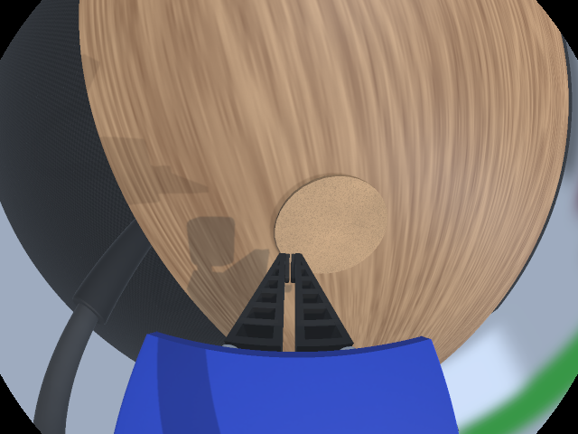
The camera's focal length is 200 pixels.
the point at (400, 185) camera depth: 157 millimetres
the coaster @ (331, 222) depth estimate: 168 millimetres
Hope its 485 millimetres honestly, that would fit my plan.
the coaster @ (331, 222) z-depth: 168 millimetres
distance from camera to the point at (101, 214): 1055 millimetres
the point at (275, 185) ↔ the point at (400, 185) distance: 107 millimetres
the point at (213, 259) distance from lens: 189 millimetres
